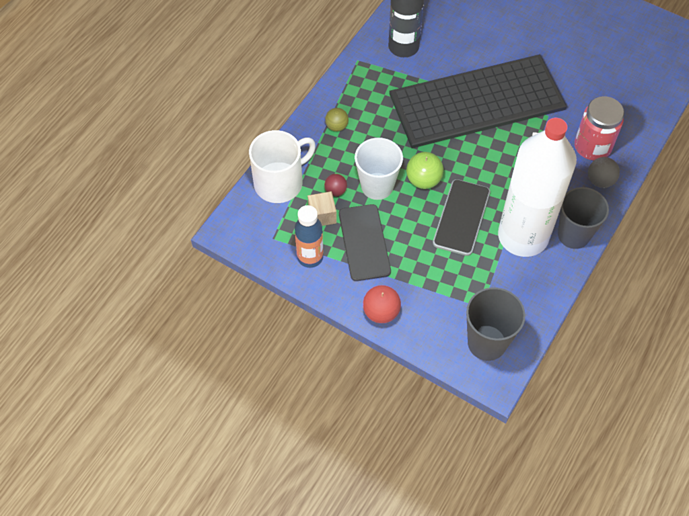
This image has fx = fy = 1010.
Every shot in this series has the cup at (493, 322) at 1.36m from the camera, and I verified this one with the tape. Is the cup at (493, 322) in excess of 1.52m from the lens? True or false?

false

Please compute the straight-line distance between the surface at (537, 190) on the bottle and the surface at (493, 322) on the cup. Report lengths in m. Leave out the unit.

0.2

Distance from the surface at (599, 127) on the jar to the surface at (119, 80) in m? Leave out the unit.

1.35

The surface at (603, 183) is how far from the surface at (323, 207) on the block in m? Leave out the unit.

0.41

